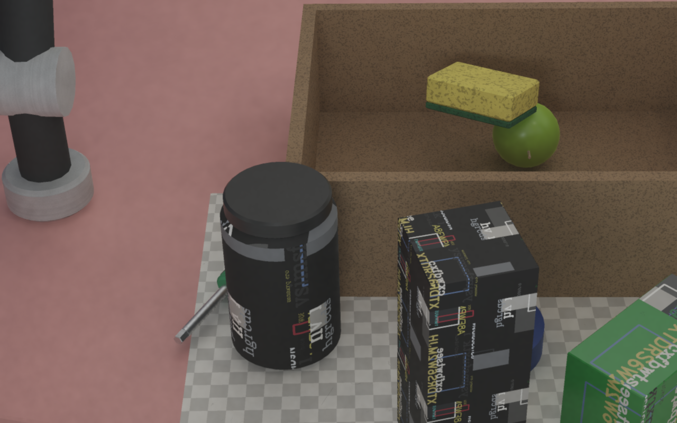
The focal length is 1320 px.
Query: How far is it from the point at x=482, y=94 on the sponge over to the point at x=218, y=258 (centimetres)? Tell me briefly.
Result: Straight line: 27.7 centimetres.
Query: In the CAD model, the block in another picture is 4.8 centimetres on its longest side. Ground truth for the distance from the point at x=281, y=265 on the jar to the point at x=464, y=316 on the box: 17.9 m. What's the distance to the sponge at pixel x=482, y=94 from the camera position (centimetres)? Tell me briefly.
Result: Roughly 117.9 centimetres.
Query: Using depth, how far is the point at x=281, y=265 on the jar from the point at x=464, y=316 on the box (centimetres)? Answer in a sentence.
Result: About 17.9 centimetres, going by the photo. Is 17.9 m a typo?
